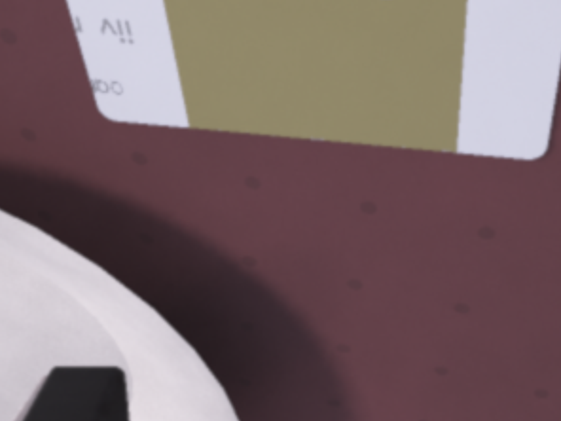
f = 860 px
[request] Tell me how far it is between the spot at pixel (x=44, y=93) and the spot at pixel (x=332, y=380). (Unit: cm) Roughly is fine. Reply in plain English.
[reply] 10cm
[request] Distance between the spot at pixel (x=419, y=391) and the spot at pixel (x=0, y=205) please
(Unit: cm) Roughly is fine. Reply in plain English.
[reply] The distance is about 11cm.
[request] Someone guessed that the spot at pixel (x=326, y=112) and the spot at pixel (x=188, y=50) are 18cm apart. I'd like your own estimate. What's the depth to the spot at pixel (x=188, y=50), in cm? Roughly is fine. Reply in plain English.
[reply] Its depth is about 16cm.
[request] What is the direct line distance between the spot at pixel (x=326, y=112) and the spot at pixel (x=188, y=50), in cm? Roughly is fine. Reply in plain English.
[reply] Just about 3cm.
